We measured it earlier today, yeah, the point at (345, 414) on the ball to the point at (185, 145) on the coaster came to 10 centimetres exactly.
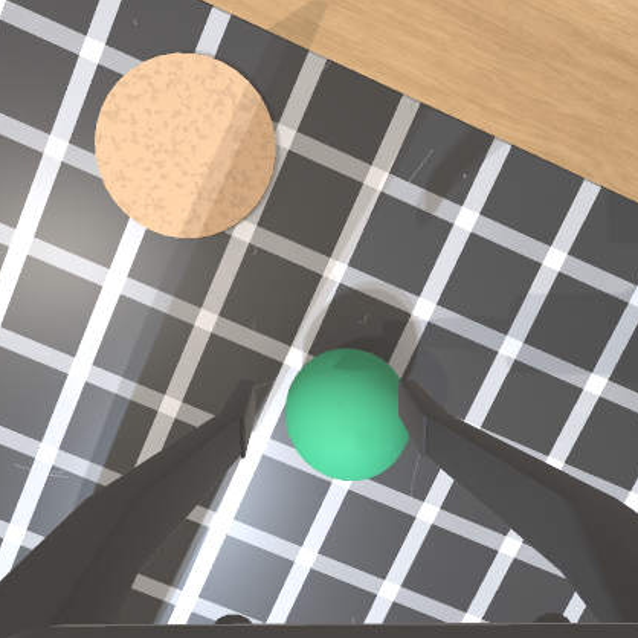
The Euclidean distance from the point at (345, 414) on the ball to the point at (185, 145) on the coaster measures 10 centimetres.
